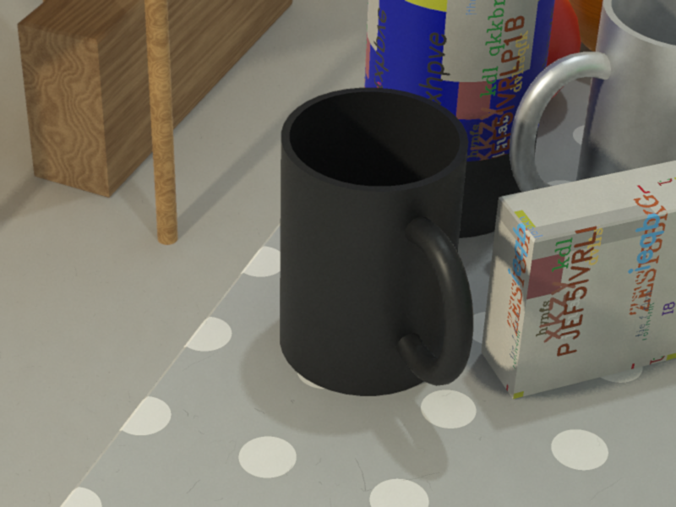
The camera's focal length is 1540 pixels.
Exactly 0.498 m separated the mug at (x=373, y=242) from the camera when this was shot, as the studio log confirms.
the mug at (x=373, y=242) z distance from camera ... 0.498 m
